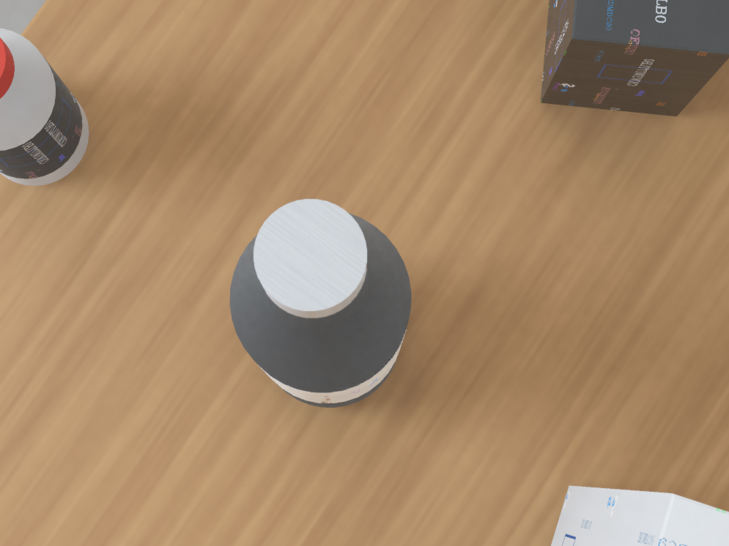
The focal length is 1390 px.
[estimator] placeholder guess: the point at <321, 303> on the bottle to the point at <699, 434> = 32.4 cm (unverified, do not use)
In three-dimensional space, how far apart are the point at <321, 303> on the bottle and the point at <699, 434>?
approx. 27.9 cm
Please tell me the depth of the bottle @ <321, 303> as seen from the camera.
approx. 36.4 cm
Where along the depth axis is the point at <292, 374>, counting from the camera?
approx. 44.6 cm
